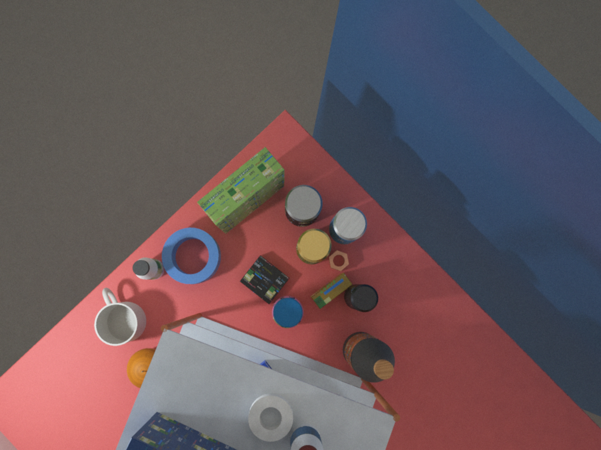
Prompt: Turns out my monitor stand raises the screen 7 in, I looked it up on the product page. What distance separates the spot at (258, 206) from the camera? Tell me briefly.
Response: 50.4 in.

